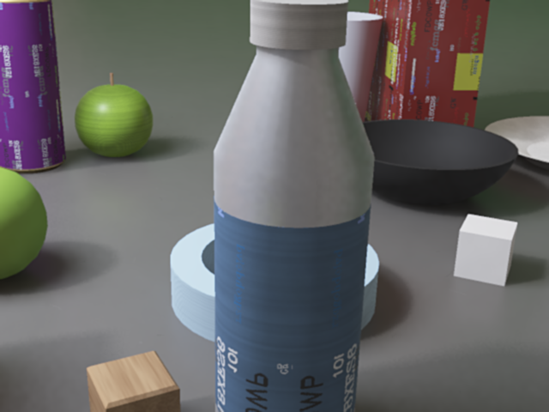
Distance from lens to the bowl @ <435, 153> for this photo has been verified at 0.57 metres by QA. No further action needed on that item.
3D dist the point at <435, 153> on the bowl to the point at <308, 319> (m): 0.37
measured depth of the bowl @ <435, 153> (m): 0.57
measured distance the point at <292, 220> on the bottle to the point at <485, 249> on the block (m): 0.21
